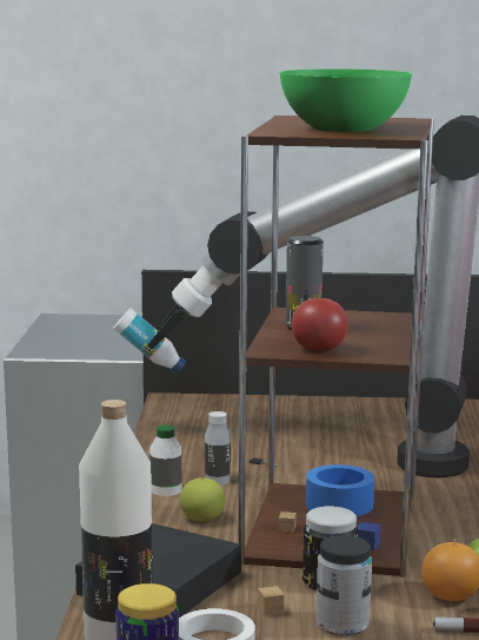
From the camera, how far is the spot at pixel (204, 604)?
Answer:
The spot at pixel (204, 604) sits about 1.76 m away.
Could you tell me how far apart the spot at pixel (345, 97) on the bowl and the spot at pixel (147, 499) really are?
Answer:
It's about 0.58 m.
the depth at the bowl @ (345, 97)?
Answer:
1.75 m from the camera.
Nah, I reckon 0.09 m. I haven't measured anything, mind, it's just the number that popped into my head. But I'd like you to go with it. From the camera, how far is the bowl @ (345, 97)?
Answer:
It's roughly 1.75 m from the lens.
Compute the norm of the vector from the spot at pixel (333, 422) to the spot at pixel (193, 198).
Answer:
About 1.65 m, straight-line.
